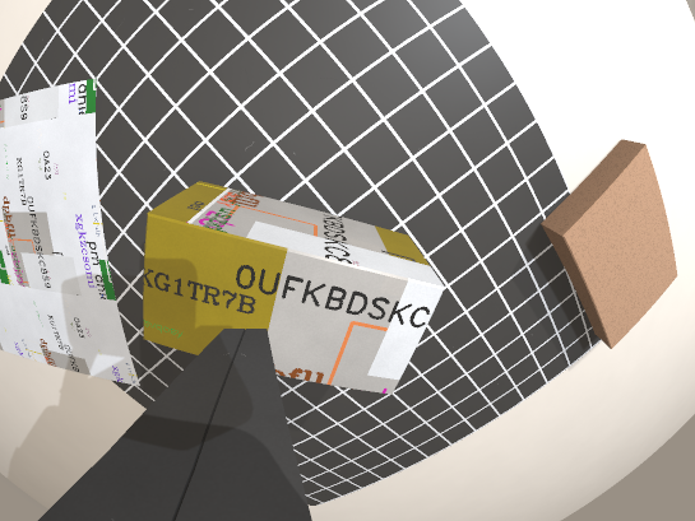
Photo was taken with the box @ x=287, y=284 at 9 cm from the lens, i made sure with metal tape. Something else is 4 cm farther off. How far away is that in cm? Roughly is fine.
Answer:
That would be 13 cm.
